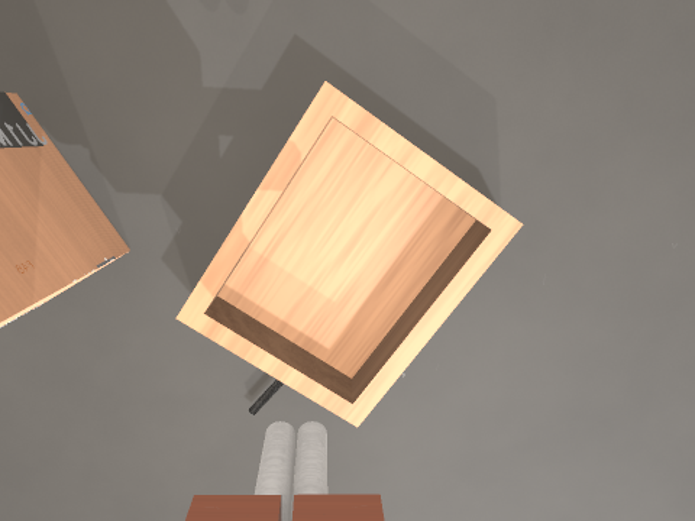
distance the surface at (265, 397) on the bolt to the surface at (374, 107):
13.1 cm
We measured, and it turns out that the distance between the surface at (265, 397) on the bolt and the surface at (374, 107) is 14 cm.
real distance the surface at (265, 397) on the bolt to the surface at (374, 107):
14 cm
